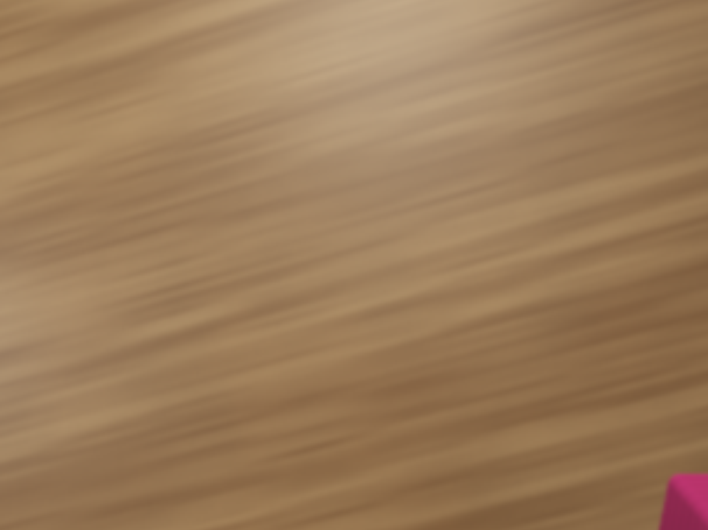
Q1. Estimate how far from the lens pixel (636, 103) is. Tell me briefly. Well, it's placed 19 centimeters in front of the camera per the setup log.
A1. In camera coordinates, pixel (636, 103) has a depth of 19 centimeters.

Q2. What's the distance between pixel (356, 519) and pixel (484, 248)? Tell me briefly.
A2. A string stretched from pixel (356, 519) to pixel (484, 248) would measure 6.8 centimeters.

